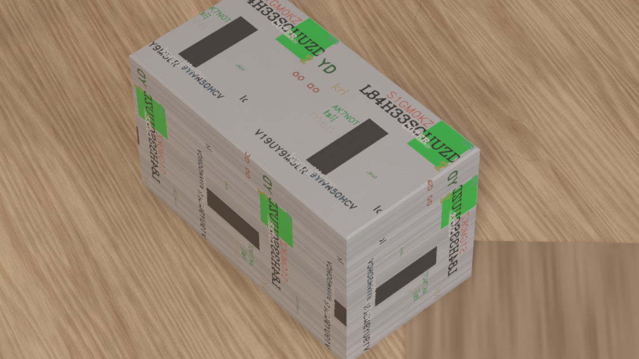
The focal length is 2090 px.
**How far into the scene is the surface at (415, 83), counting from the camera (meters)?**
0.9 meters

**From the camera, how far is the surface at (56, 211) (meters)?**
0.852 meters

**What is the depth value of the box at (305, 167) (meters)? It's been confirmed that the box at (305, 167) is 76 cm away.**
0.76 meters

